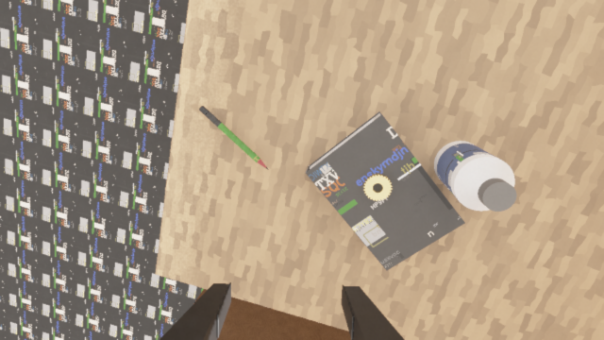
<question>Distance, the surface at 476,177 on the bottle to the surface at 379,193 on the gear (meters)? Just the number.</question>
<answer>0.114</answer>
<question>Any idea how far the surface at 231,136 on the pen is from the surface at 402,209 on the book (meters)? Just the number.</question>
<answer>0.246</answer>
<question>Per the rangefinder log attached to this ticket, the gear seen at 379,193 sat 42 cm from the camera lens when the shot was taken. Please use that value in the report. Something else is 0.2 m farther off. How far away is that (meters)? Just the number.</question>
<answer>0.62</answer>
